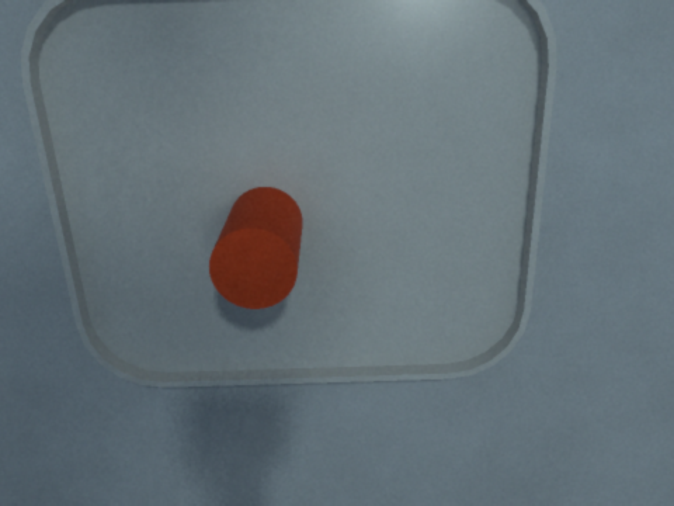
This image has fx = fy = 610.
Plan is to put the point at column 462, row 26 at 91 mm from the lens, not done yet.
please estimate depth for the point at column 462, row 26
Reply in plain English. In camera coordinates, the point at column 462, row 26 has a depth of 243 mm.
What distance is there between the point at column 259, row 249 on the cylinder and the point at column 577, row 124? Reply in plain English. The 3D distance between the point at column 259, row 249 on the cylinder and the point at column 577, row 124 comes to 147 mm.
